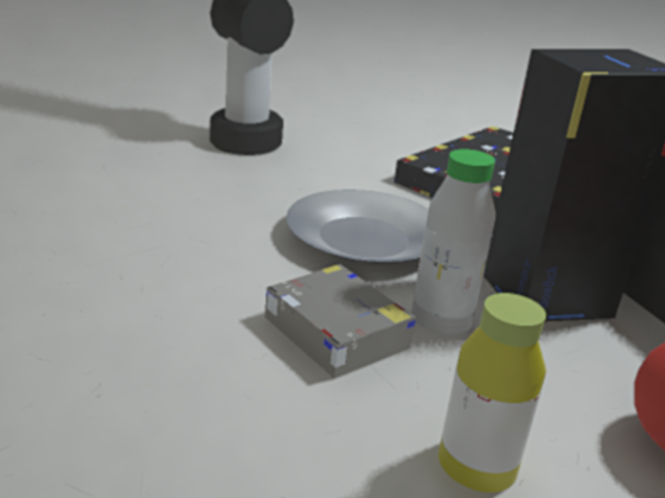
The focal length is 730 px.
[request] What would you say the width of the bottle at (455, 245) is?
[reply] About 4.3 centimetres
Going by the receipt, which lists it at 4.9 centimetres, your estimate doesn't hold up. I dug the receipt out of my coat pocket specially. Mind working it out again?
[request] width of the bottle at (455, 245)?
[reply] 4.9 centimetres
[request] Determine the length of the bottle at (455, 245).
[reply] About 15.3 centimetres
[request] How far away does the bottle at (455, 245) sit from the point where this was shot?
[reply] About 57.1 centimetres
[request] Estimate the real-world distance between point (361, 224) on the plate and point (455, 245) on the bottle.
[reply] About 20.9 centimetres
